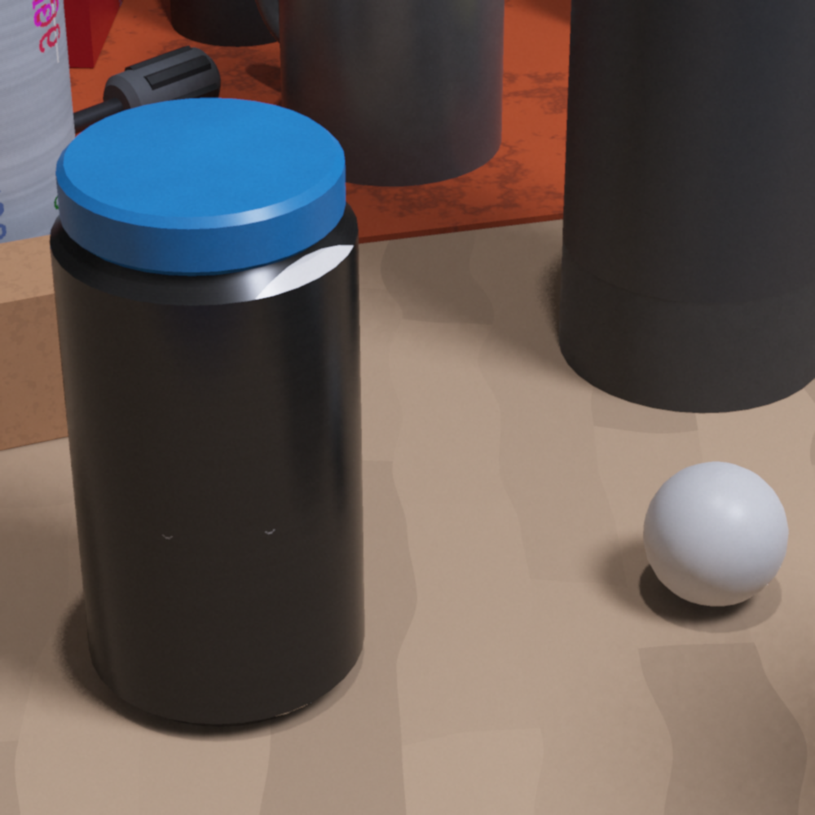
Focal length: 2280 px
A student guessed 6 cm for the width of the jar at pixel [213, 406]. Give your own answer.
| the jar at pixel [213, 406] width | 7.3 cm |
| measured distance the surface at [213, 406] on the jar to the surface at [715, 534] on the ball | 15.4 cm |
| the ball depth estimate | 60.9 cm |
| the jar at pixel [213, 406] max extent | 15.9 cm |
